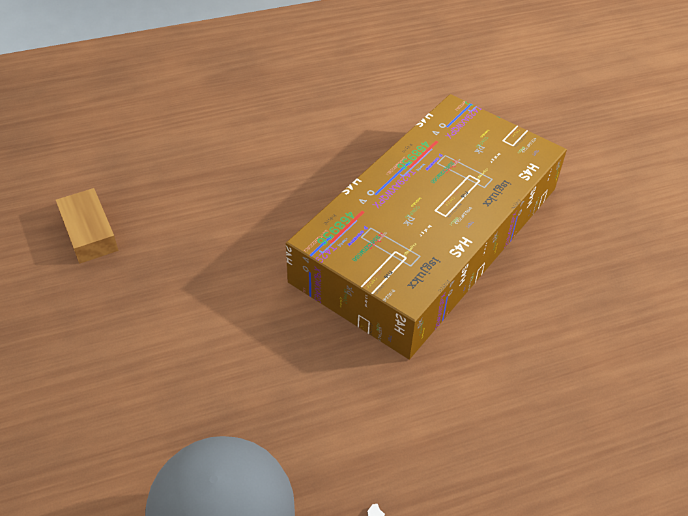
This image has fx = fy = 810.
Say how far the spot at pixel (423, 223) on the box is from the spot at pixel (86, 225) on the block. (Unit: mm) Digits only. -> 208
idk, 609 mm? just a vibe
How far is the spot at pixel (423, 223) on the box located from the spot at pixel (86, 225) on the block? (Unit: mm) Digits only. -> 208
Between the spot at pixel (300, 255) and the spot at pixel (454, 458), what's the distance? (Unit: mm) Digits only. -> 141
